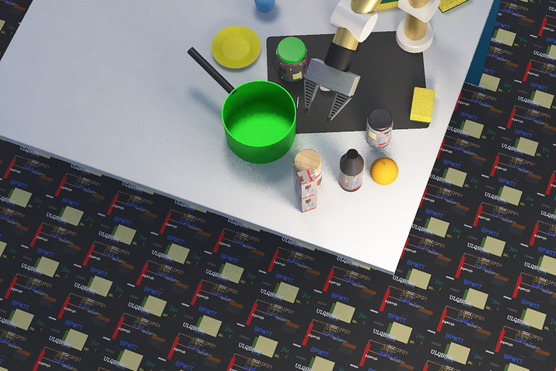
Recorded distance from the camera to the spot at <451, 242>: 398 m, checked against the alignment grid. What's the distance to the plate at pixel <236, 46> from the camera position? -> I'd say 349 cm.
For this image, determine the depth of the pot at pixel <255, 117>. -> 339 cm, roughly.
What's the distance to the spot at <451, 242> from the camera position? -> That 398 m doesn't fit this picture. I'd estimate 398 cm.
